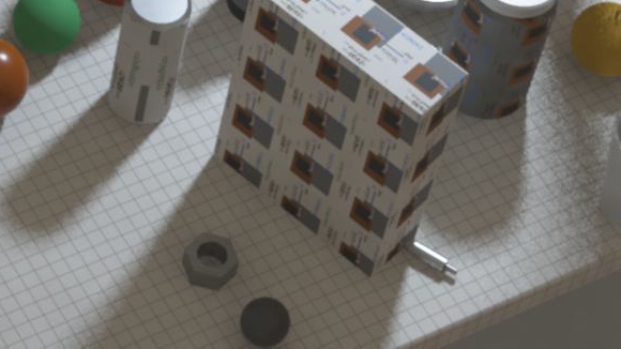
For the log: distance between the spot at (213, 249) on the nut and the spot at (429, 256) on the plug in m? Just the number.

0.18

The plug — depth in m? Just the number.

2.62

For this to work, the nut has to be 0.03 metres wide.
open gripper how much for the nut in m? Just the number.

0.04

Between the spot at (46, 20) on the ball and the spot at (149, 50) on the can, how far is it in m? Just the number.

0.11

